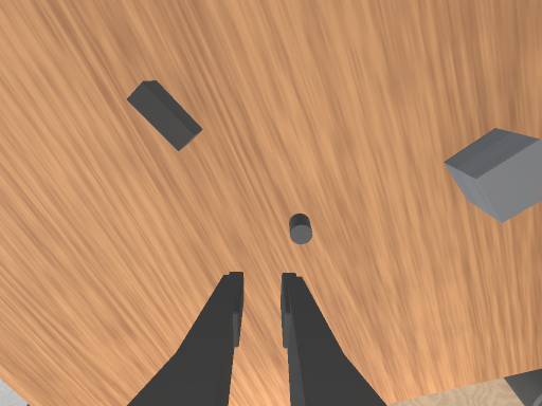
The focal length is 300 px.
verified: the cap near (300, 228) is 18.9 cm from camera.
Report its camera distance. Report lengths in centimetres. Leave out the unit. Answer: 18.9
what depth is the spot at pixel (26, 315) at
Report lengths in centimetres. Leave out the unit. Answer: 24.6
